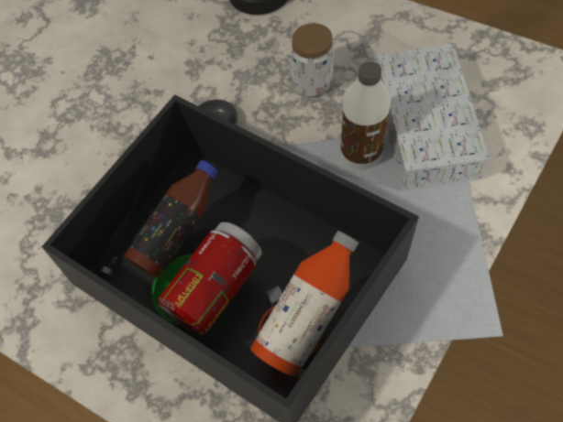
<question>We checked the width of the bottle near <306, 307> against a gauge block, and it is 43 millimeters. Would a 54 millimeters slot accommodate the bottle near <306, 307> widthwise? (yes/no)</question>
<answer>Yes.</answer>
